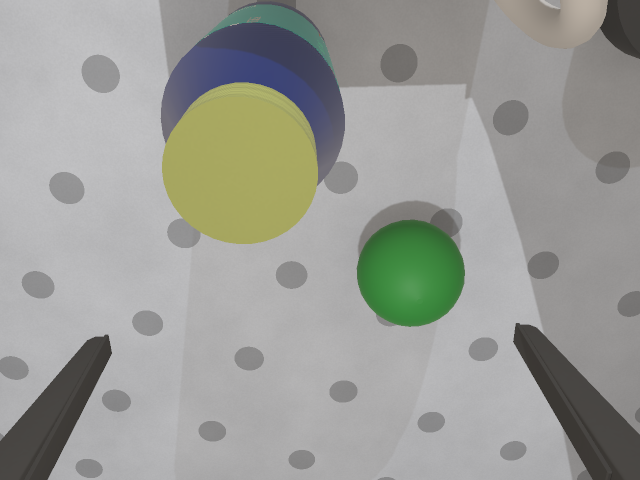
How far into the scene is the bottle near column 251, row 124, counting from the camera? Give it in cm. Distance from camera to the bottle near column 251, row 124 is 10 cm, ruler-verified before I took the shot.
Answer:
10
